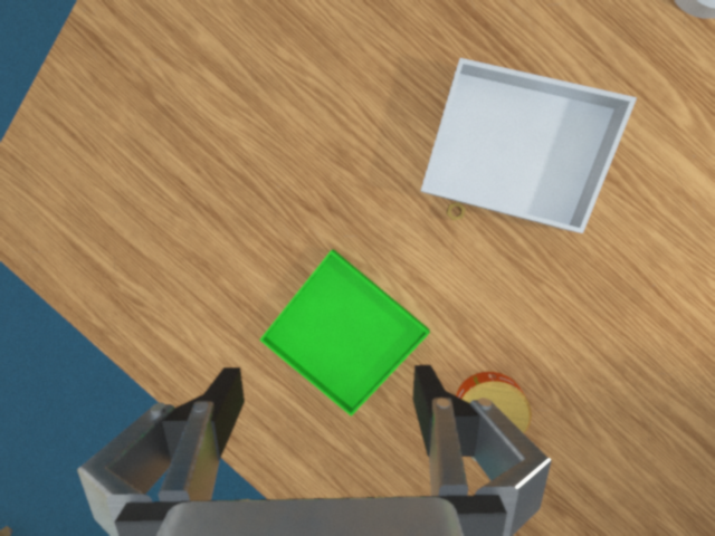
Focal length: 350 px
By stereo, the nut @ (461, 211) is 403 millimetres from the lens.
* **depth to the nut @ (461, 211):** 403 millimetres
